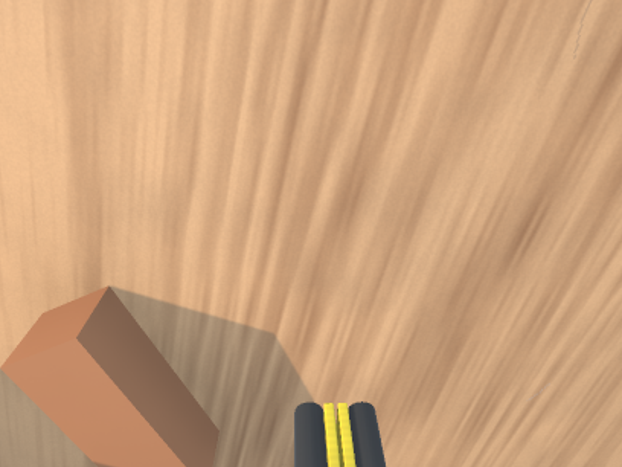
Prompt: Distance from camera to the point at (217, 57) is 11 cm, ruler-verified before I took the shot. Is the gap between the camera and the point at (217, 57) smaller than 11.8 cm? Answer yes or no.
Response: yes

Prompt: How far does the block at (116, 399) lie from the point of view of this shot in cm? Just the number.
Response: 12.2

